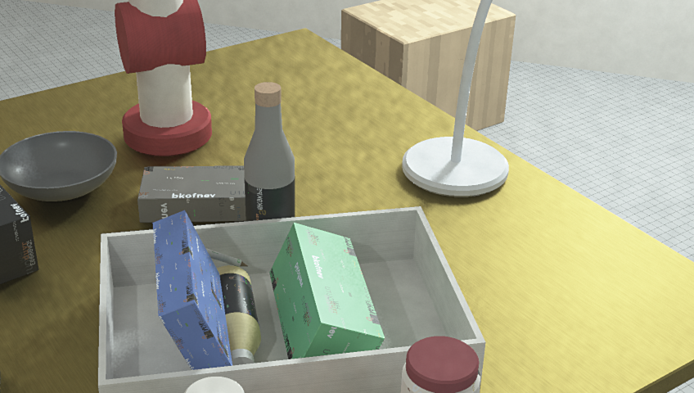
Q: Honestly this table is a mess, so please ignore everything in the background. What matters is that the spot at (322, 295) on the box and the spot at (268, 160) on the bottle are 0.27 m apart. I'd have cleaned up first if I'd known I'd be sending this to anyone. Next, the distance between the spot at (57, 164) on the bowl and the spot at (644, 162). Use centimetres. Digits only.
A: 284.9
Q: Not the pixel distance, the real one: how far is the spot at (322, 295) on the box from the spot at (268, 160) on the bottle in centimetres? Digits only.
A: 27
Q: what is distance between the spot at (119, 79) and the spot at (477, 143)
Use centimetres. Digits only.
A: 83.1
